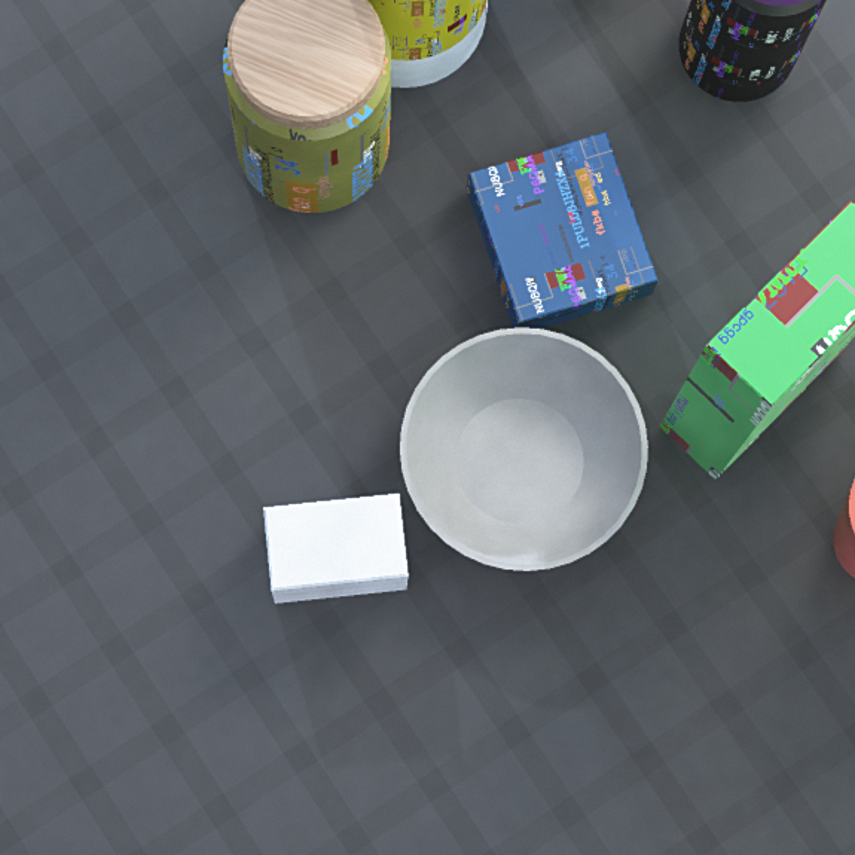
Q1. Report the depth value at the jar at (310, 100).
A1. It's roughly 43.6 in from the lens.

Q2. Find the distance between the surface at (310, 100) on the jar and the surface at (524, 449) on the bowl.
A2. That's roughly 8.7 in.

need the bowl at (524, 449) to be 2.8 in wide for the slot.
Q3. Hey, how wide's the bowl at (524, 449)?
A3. roughly 4.8 in

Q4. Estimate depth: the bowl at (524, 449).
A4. Roughly 47.8 in.

